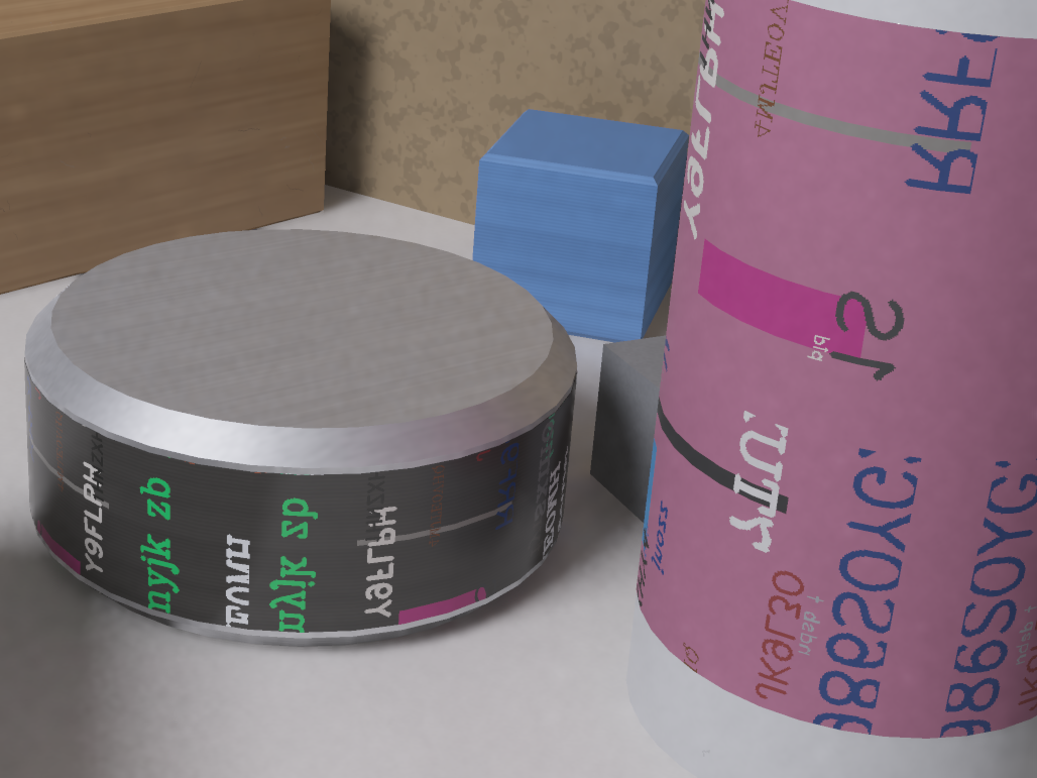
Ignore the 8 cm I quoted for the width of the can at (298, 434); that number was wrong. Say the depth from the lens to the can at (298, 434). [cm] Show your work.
Actual size: about 8.1 cm
Edge pixels: (27, 437), (570, 437)
Size in the image = 570 - 27 = 543 px
Focal length: about 1890 px
Depth = focal length * actual size / size in the image = 1890 * 8.1 / 543 = 28.2 cm
